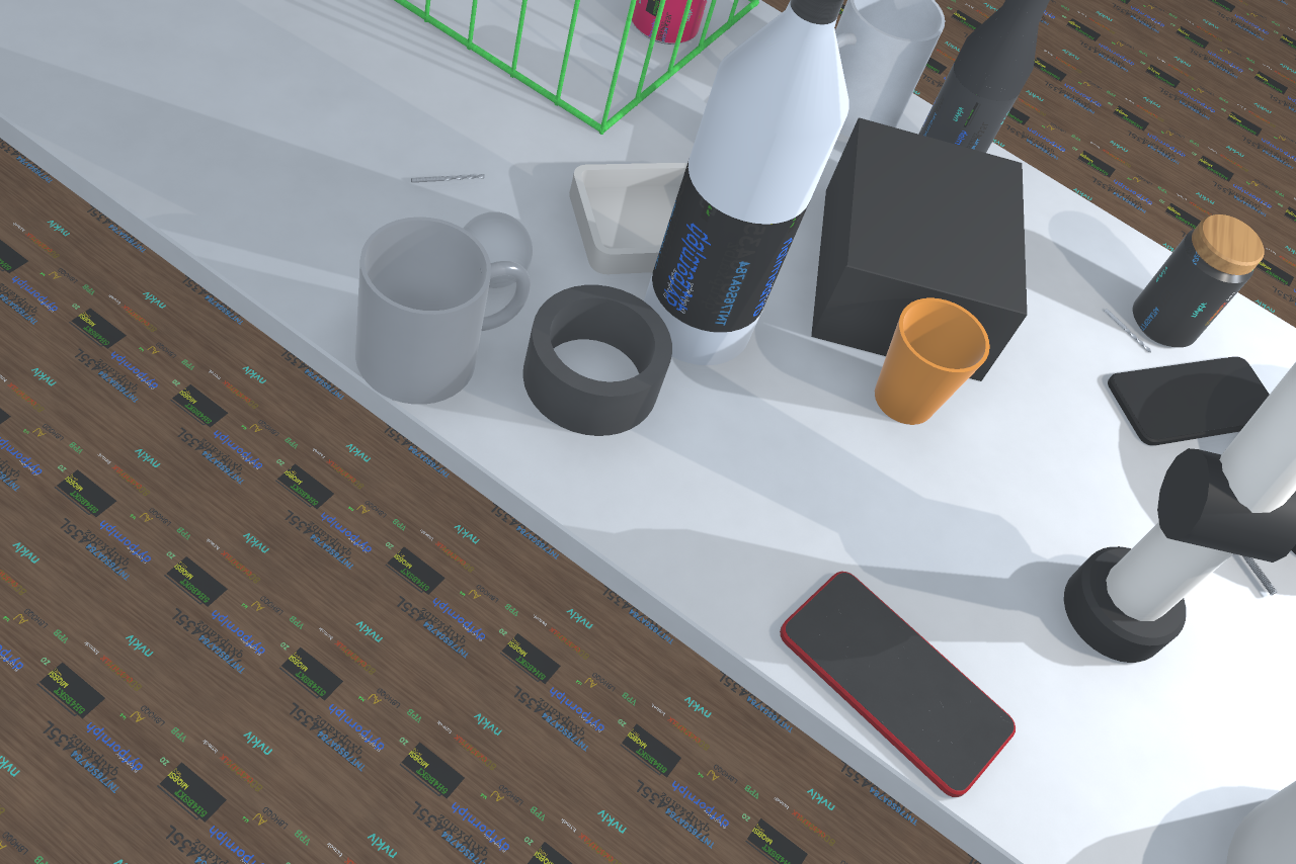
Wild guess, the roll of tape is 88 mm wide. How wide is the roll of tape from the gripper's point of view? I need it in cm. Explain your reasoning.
Depth ≈ 91.5 cm
Edge pixels: (529, 343), (663, 377)
Apparent size = √((663 - 529)² + (377 - 343)²) = 138 px
Focal length ≈ 1310 px
True size = depth × apparent size / focal length = 91.5 × 138 / 1310 = 9.6 cm
